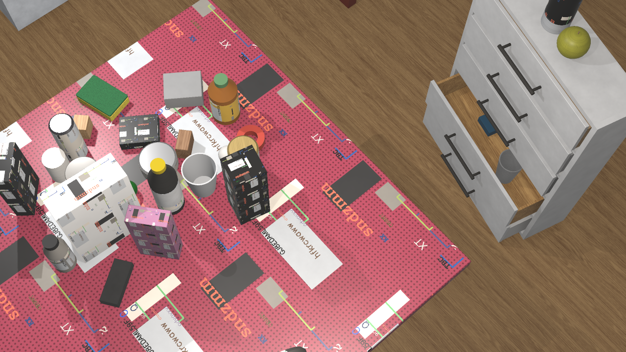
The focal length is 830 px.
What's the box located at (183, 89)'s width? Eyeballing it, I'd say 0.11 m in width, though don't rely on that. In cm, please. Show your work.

Depth ≈ 187.9 cm
Opposite edges: (163, 91), (202, 88)
Span in the image = √((202 - 163)² + (91 - 88)²) = 39 px
Real span = depth · span in the image / focal length = 187.9 · 39 / 830 = 8.8 cm
